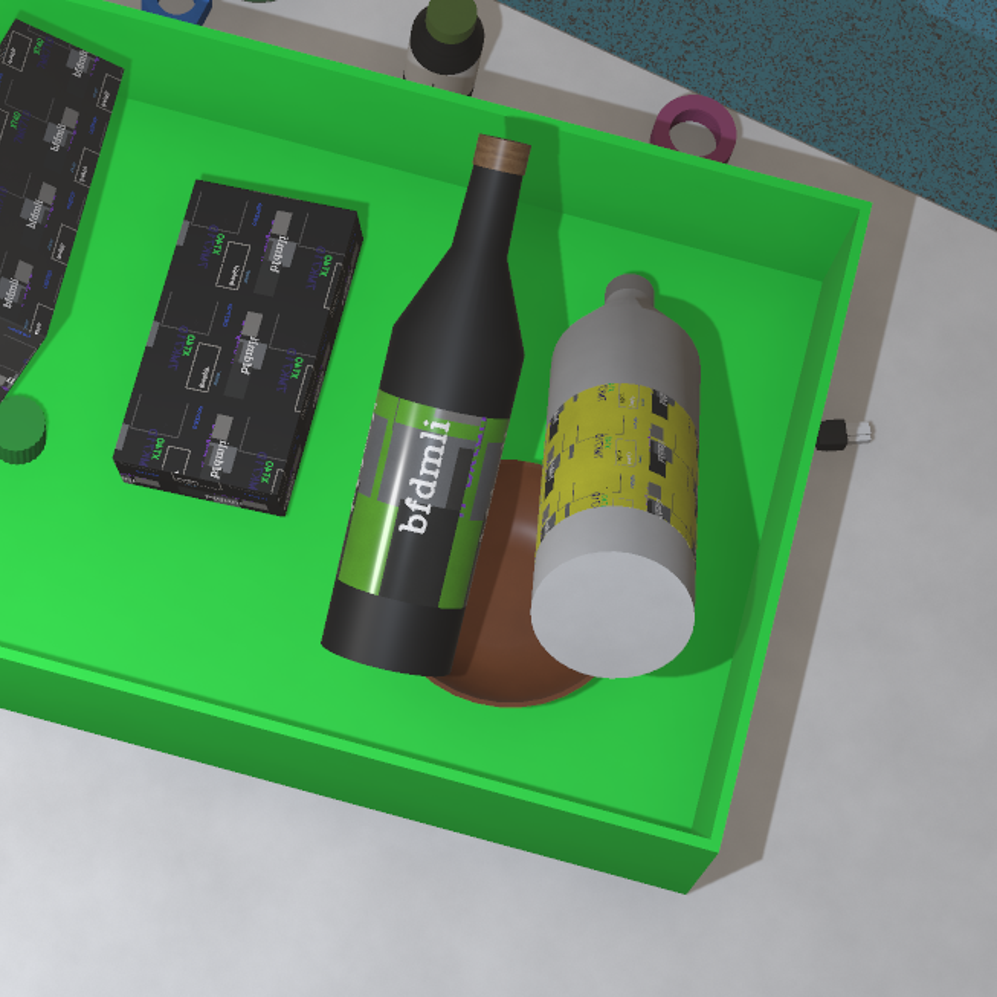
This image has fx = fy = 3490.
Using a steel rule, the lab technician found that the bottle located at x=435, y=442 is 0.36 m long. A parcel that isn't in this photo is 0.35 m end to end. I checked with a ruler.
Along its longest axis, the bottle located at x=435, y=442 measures 0.36 m.
